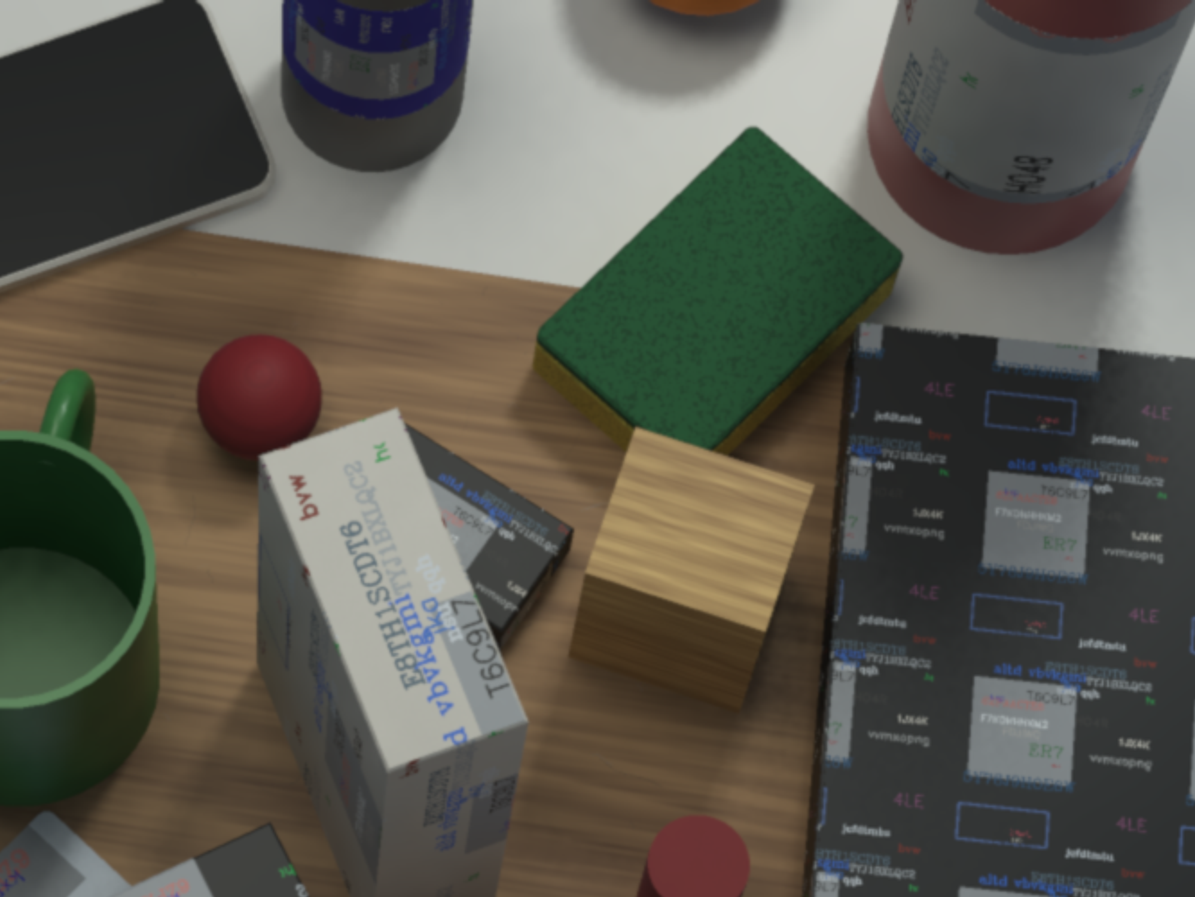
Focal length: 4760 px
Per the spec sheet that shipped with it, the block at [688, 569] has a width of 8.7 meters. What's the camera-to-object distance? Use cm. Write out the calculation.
8.7 meters can't be right, so I'll go by the picture.
Actual span ~ 5.6 cm
Opposite edges: (598, 539), (775, 598)
Apparent span = sqrt((775 - 598)**2 + (598 - 539)**2) = 187 px
Depth = focal length * actual span / apparent span = 4760 * 5.6 / 187 = 142.5 cm
